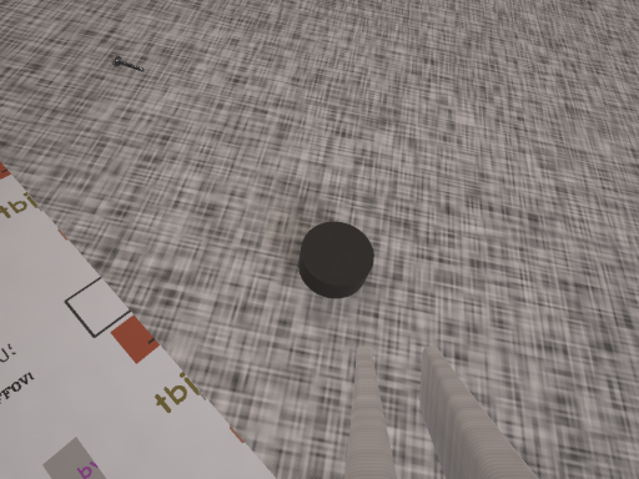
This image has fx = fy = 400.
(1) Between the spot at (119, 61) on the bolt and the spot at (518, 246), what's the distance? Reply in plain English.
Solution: The Euclidean distance from the spot at (119, 61) on the bolt to the spot at (518, 246) measures 27.7 centimetres.
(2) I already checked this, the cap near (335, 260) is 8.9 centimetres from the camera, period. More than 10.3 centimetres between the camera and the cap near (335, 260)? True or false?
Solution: false
